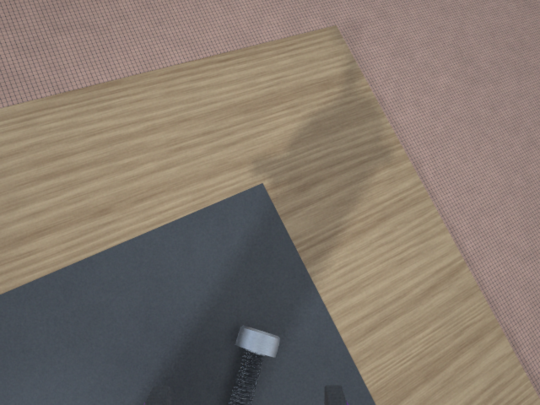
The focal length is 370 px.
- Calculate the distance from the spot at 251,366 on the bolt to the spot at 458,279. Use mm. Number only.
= 261
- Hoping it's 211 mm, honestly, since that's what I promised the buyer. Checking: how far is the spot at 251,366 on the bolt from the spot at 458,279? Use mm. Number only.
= 261
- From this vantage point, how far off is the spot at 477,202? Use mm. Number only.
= 1568
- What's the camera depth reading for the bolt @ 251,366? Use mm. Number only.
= 321
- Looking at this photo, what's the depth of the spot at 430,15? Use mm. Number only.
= 1806
